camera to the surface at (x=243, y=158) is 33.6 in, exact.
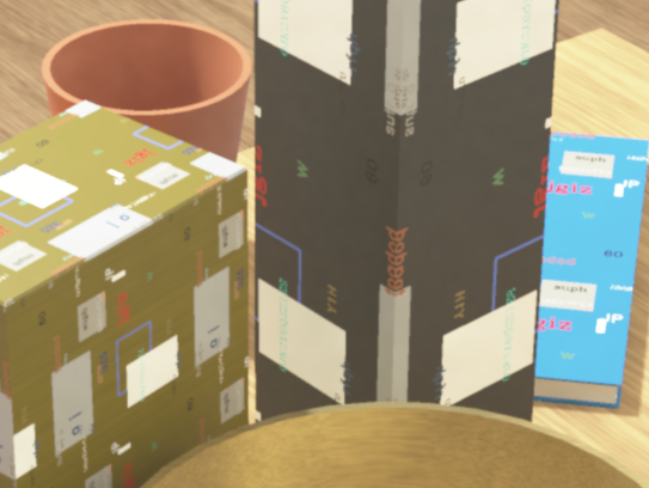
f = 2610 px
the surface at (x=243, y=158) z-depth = 33.6 in
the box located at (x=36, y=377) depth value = 21.7 in
